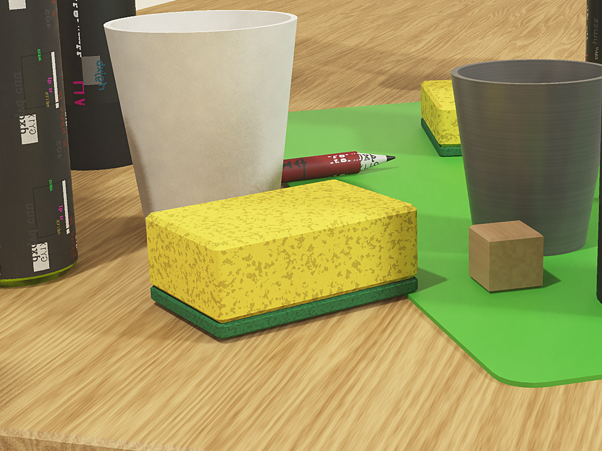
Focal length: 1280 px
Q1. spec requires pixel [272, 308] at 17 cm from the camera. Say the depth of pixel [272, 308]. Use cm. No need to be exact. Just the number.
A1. 49

